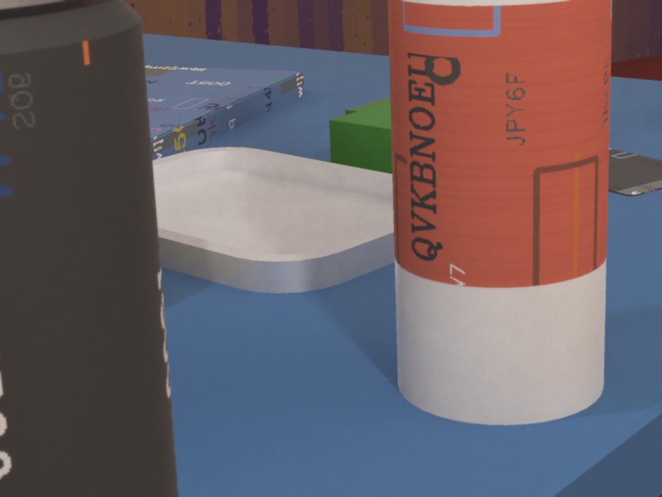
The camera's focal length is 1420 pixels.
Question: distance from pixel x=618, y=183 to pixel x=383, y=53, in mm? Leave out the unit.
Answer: 3428

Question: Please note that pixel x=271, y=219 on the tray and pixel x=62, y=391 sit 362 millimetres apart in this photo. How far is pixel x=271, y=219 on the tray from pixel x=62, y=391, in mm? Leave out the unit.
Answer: 362

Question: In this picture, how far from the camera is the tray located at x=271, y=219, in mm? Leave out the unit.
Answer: 634

